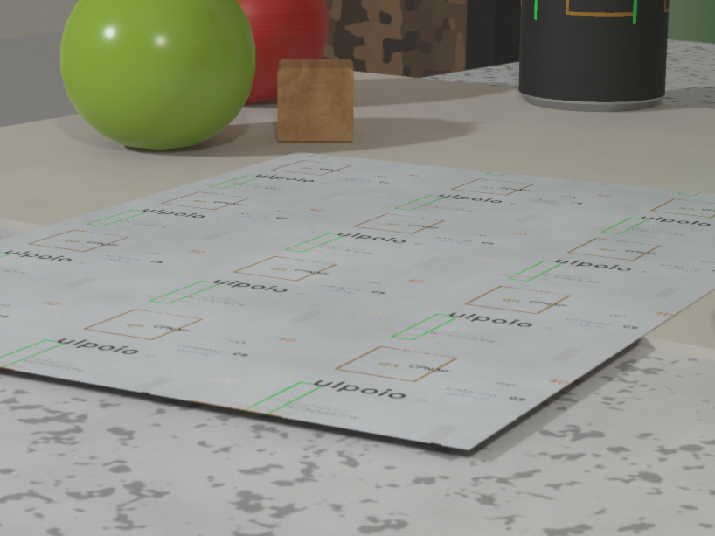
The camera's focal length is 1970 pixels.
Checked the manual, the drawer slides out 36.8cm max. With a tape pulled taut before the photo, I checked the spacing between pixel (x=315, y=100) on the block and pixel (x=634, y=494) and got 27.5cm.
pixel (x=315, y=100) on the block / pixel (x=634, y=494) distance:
27.5cm.
